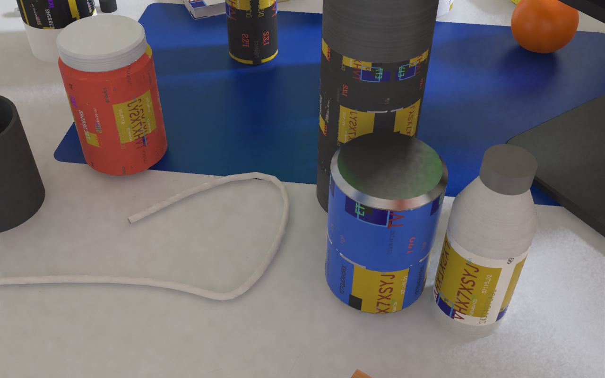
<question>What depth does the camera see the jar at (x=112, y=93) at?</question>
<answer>498 millimetres</answer>
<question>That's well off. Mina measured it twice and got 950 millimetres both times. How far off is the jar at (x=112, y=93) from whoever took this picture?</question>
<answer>950 millimetres</answer>
